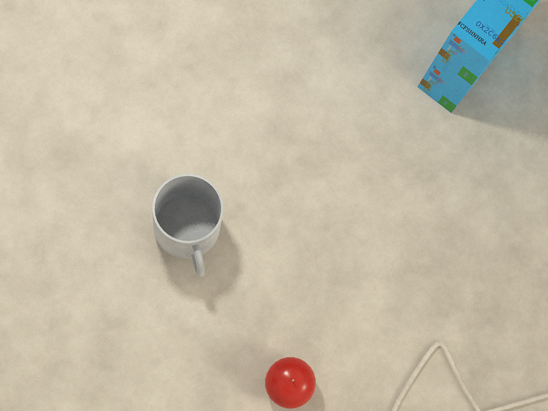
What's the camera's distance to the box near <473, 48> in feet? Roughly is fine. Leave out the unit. 5
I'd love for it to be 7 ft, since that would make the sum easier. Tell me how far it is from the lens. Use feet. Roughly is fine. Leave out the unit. 5
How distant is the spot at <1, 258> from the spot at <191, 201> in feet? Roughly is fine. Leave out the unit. 1
